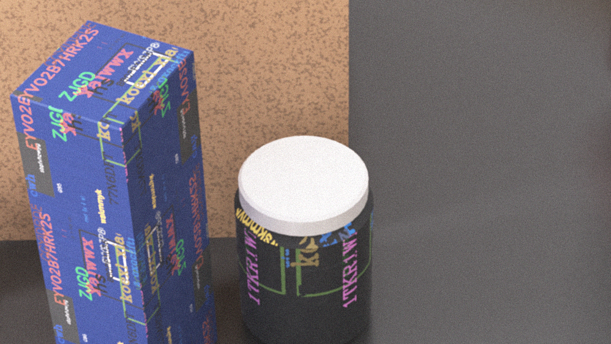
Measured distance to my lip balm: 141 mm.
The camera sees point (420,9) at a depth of 1199 mm.
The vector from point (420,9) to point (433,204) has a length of 234 mm.
